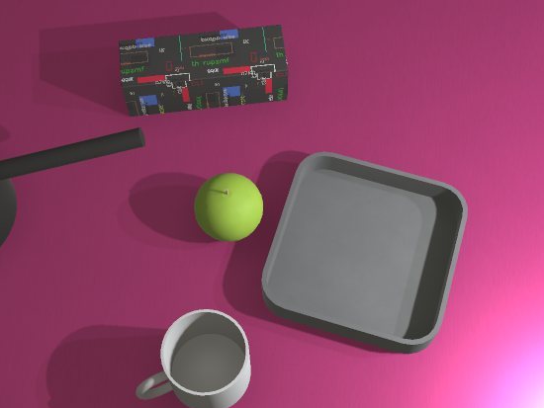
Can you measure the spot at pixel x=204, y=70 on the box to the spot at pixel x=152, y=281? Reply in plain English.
The Euclidean distance from the spot at pixel x=204, y=70 on the box to the spot at pixel x=152, y=281 measures 26 centimetres.
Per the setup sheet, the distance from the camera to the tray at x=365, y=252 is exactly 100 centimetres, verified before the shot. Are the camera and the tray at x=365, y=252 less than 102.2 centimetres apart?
Yes.
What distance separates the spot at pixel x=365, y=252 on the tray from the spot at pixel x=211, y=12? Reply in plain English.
A string stretched from the spot at pixel x=365, y=252 on the tray to the spot at pixel x=211, y=12 would measure 38.1 centimetres.
